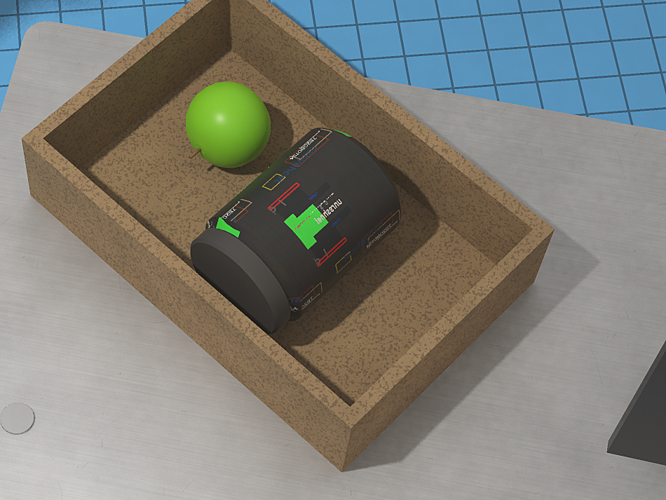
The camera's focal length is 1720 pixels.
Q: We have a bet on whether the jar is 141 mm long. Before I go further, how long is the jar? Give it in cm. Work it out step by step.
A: Distance from the camera ≈ 114.3 cm
Opposite edges: (224, 296), (374, 156)
Size in pixels = √((374 − 224)² + (296 − 156)²) = 205 px
True size = distance from the camera × size in pixels / focal length = 114.3 × 205 / 1720 = 13.6 cm
